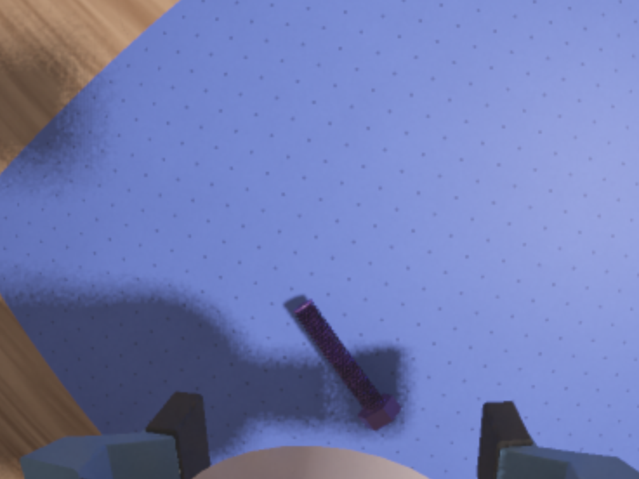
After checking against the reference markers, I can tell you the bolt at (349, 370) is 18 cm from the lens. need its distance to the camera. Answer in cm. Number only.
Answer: 18
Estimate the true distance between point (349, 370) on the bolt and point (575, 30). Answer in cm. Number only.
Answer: 13.4
